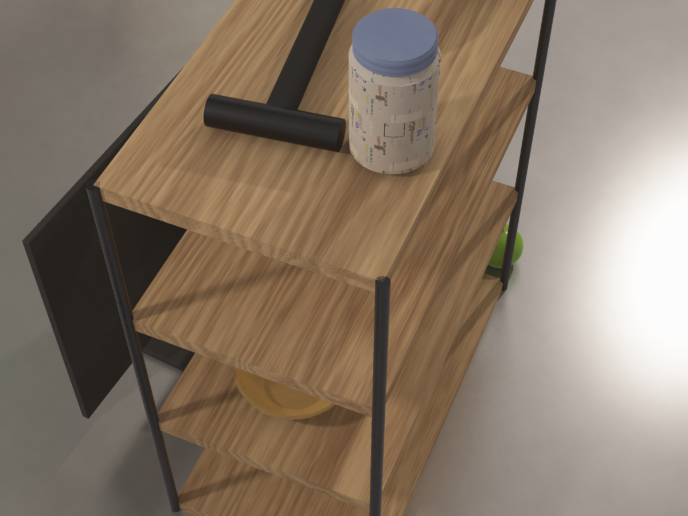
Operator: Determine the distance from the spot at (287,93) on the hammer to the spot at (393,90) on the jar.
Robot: 127 mm
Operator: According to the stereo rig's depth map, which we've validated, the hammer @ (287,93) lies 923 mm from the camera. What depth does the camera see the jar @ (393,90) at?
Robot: 825 mm
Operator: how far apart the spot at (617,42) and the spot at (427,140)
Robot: 1033 mm
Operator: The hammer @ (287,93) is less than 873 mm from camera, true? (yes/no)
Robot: No
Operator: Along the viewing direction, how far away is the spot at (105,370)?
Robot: 1296 mm
